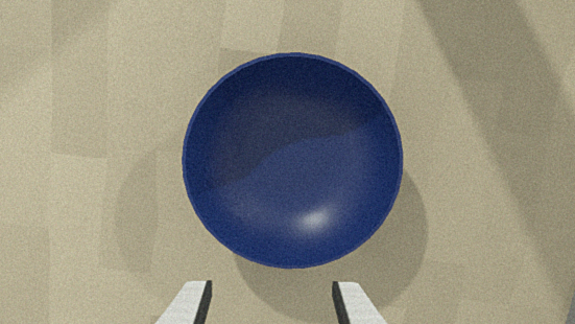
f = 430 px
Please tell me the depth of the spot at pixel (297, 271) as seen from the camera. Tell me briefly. It's roughly 42.9 centimetres from the lens.
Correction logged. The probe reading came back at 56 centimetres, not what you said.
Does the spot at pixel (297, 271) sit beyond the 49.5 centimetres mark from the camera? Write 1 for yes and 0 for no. 1
